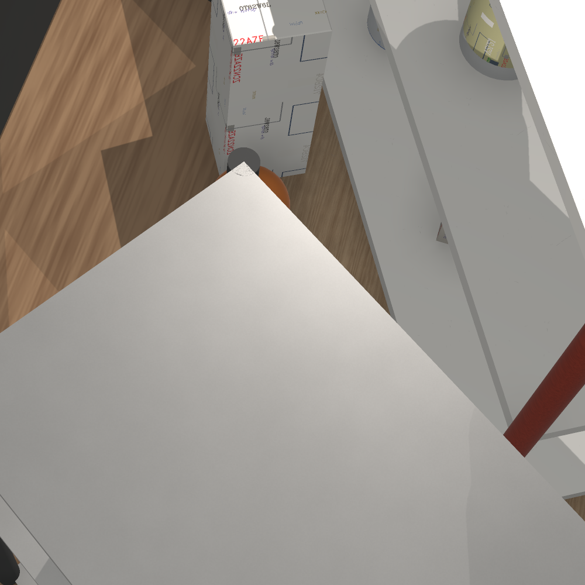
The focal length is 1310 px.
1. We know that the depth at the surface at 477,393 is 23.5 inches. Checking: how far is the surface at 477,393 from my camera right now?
23.5 inches.
